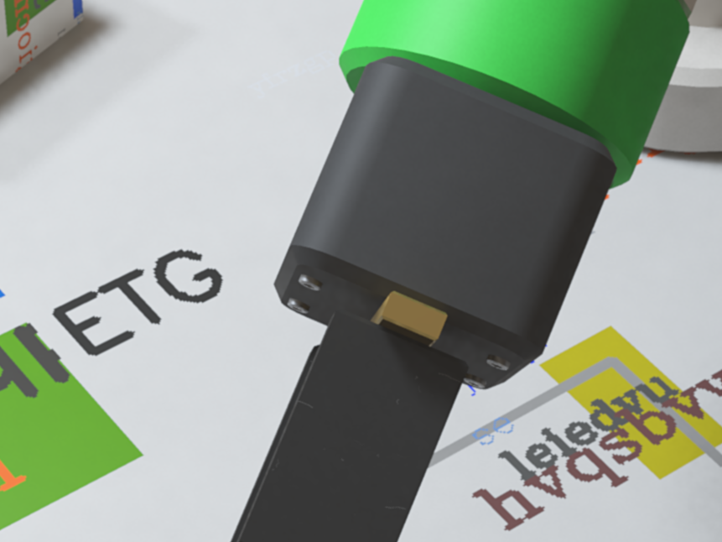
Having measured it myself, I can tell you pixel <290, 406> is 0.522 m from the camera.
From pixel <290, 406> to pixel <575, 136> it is 0.085 m.
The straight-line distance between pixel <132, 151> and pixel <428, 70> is 0.273 m.
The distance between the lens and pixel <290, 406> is 0.522 m.
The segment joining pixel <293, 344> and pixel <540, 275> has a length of 0.221 m.
